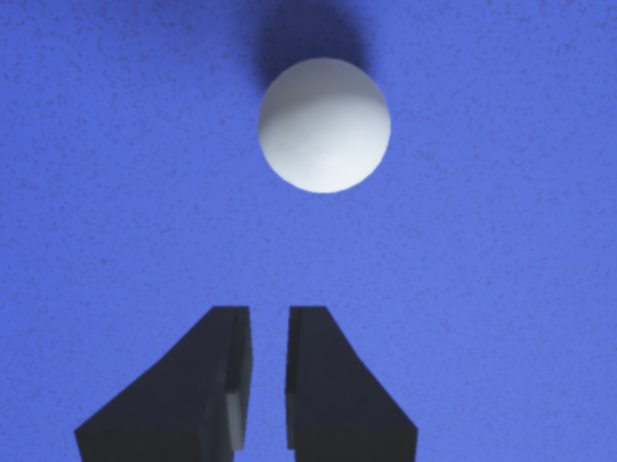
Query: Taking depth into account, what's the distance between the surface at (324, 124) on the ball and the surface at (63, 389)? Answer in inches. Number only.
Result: 5.6
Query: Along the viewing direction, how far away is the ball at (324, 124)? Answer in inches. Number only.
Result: 5.9
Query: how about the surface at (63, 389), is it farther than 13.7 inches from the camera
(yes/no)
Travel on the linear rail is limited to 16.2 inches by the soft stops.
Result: no
